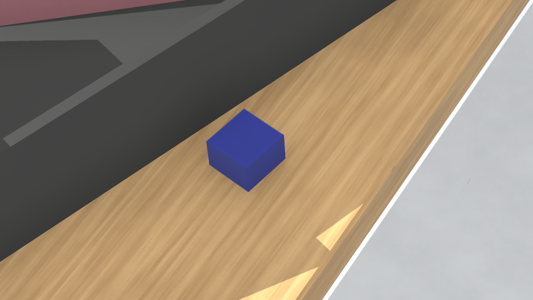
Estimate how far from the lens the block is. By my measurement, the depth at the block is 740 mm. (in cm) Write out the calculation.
Distance ≈ 74.0 cm (your figure)
So the depth is 74.0 cm.
